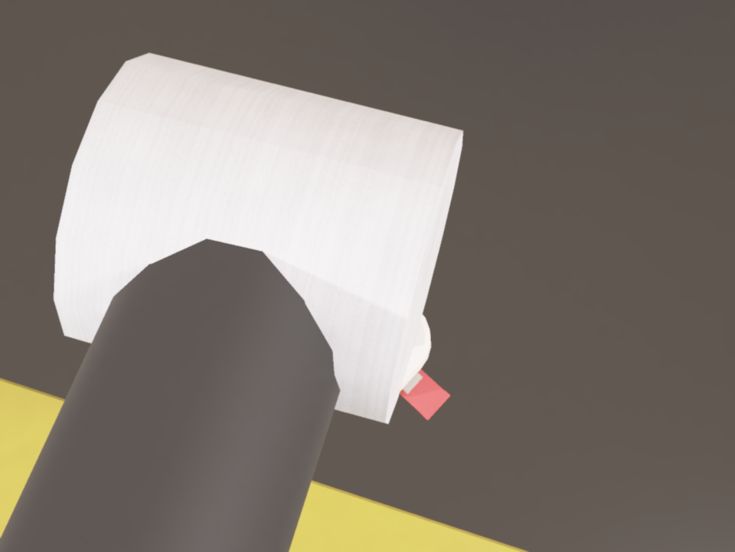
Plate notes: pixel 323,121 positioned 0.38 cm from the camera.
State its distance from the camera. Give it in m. 0.38 cm can't be right. It looks like about 0.381 metres.
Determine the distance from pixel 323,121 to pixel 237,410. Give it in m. Somewhere around 0.098 metres.
